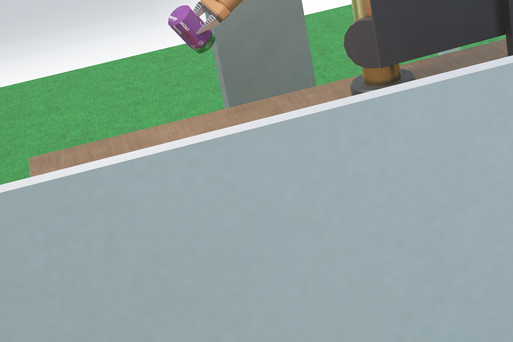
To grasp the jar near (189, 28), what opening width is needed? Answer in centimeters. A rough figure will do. 6 centimeters
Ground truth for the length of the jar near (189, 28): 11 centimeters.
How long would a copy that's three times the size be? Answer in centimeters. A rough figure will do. 33 centimeters
